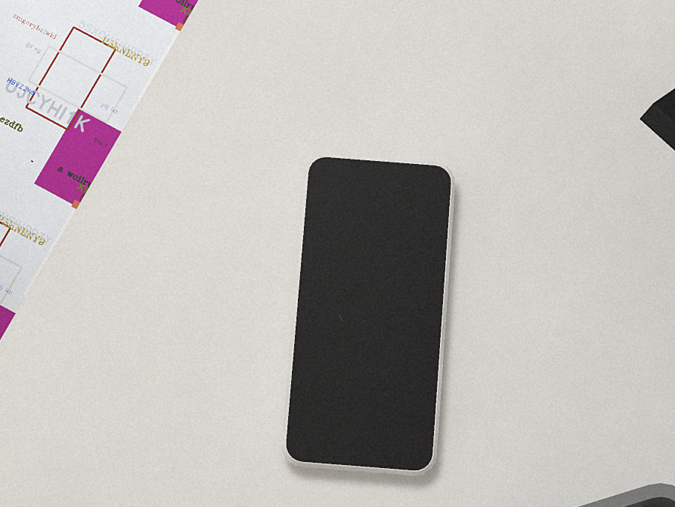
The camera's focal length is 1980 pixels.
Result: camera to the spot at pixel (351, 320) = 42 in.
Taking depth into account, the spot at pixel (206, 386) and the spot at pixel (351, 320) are 3.4 in apart.
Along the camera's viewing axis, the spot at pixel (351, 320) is 42 in out.
